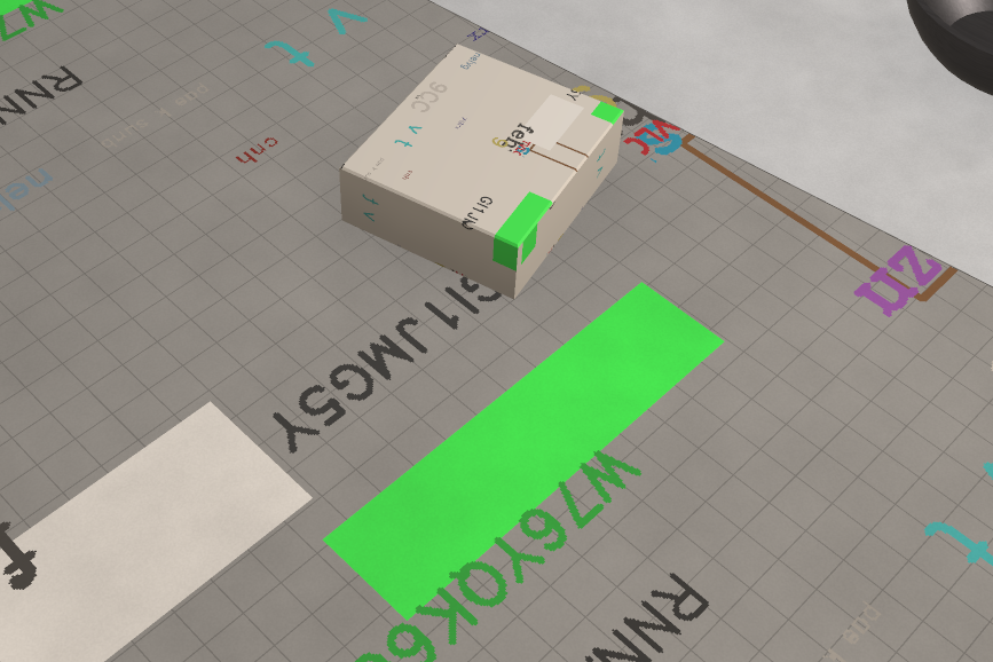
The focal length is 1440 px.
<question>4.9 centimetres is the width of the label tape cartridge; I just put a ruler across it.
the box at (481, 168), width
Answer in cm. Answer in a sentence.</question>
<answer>It's about 7.9 centimetres across.</answer>
